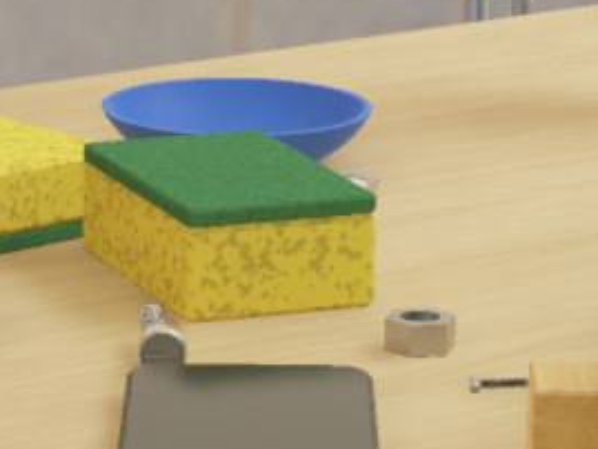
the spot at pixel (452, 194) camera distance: 138.1 cm
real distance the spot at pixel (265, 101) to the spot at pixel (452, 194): 10.6 cm
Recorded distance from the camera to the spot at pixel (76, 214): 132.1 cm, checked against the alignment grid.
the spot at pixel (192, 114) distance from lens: 146.5 cm
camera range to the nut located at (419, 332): 118.9 cm
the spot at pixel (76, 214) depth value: 132.1 cm
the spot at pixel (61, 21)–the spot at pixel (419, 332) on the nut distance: 319 cm
